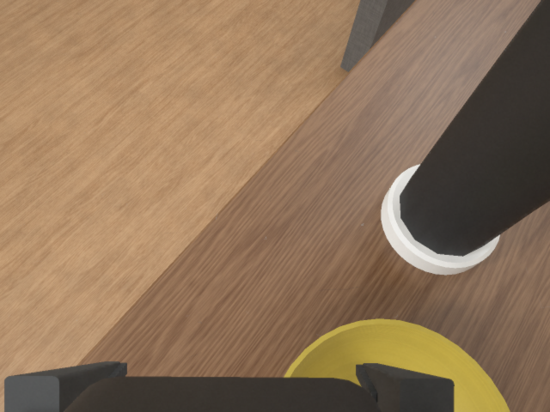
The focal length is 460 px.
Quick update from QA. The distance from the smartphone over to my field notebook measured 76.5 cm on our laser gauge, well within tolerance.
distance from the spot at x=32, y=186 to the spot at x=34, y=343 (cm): 38.6
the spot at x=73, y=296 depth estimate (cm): 103
